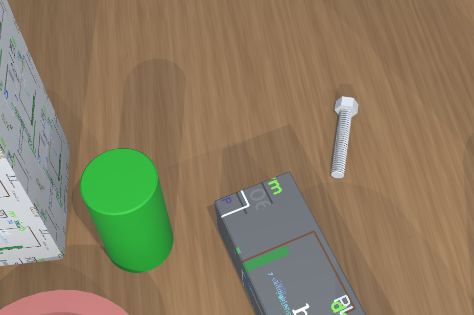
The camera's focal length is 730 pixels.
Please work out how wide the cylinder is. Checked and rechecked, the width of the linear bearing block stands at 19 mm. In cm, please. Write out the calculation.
Depth ~ 35.7 cm
Edge pixels: (95, 225), (163, 195)
Span in the image = sqrt((163 - 95)**2 + (225 - 195)**2) = 74 px
True span = depth * span in the image / focal length = 35.7 * 74 / 730 = 3.6 cm
